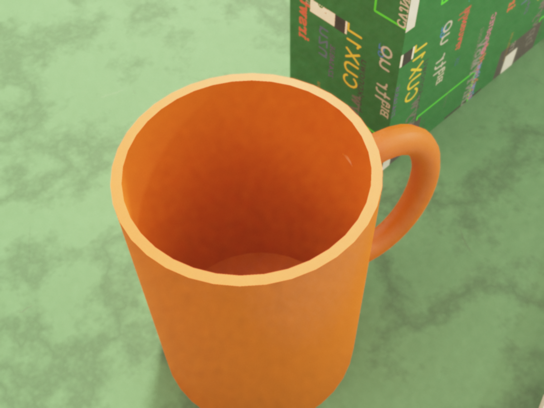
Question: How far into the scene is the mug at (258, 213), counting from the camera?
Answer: 27.2 centimeters

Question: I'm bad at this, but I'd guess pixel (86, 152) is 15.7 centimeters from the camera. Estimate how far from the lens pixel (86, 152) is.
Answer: 33.5 centimeters

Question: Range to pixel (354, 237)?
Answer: 18 centimeters

